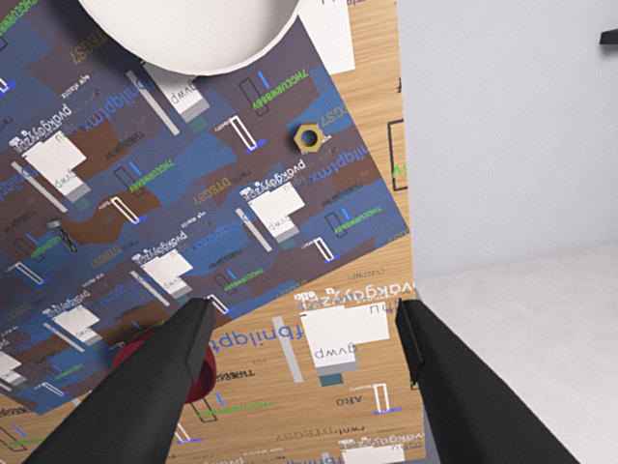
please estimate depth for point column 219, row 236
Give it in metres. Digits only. 0.386
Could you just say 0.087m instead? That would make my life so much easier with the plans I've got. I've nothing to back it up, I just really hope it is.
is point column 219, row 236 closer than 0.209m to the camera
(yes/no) no
